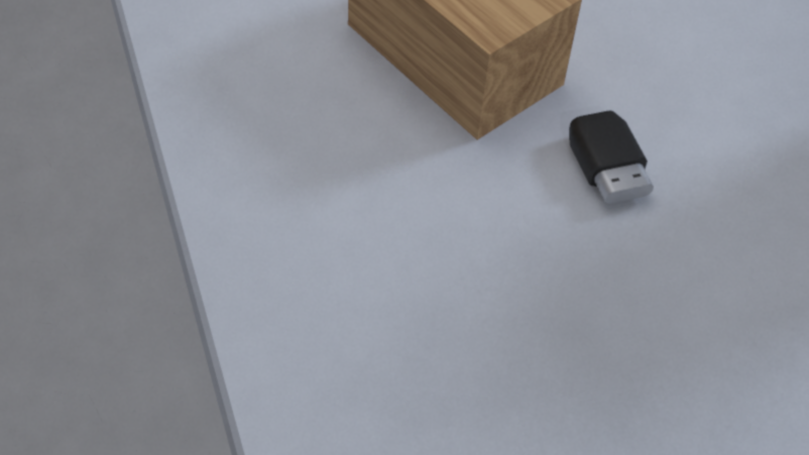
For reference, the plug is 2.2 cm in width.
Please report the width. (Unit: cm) 2.2 cm
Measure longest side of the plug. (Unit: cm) 3.5 cm
